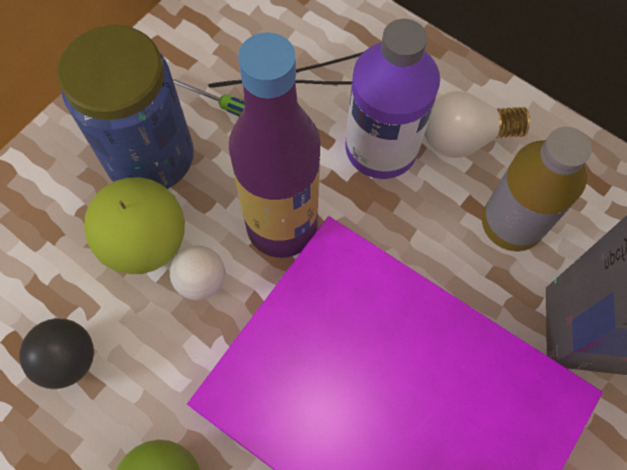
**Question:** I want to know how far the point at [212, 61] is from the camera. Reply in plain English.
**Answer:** Maybe 24.7 inches.

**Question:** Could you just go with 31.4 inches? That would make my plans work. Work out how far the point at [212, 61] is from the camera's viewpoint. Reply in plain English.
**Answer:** 24.7 inches, roughly.

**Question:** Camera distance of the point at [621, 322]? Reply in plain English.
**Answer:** The camera is 15.8 inches from the point at [621, 322].

